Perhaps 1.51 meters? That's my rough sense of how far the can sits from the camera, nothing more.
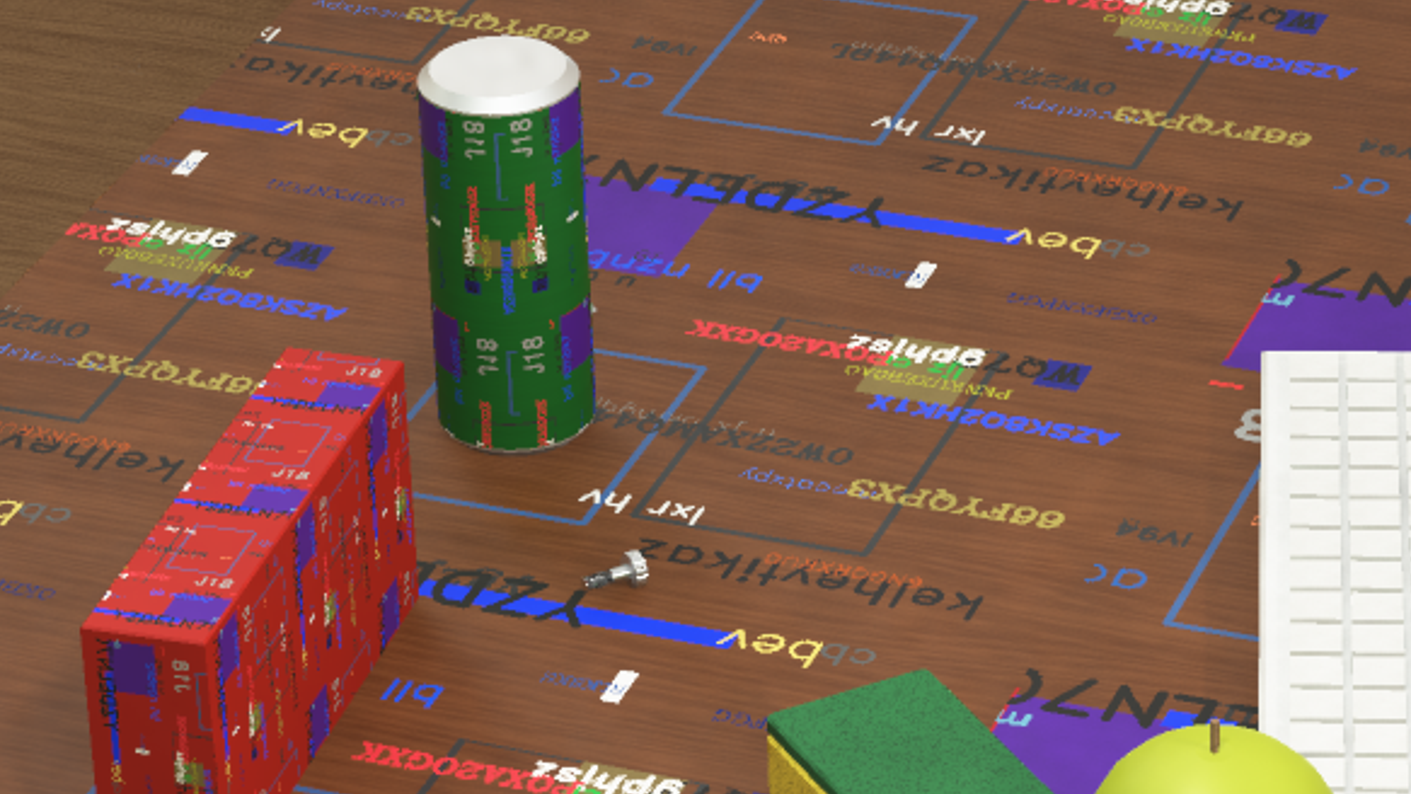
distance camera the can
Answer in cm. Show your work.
Real span ≈ 14.2 cm
Opposite edges: (496, 36), (518, 457)
Span in the image = √((518 - 496)² + (457 - 36)²) = 422 px
Focal length ≈ 6330 px
Distance from the camera = focal length × real span / span in the image = 6330 × 14.2 / 422 = 213.0 cm
